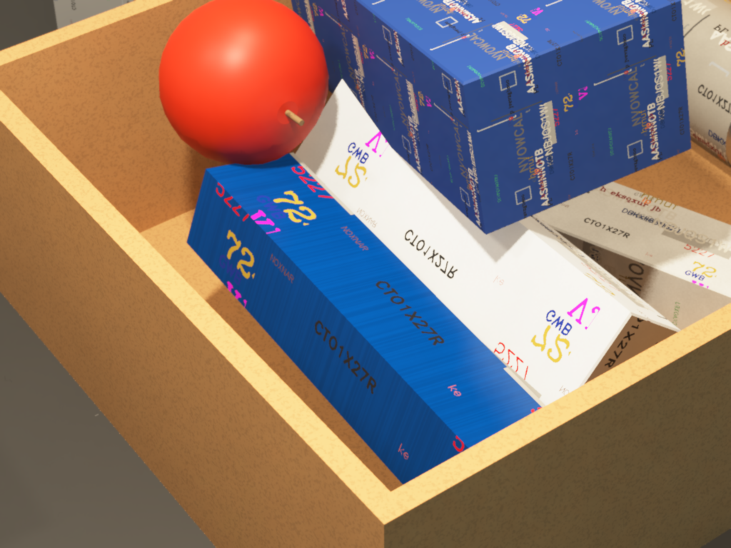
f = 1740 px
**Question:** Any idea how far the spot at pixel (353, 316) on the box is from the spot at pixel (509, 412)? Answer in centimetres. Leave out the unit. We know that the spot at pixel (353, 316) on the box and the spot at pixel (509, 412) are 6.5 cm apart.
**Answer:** 6.5

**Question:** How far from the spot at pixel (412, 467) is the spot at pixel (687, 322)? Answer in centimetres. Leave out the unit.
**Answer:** 15.8

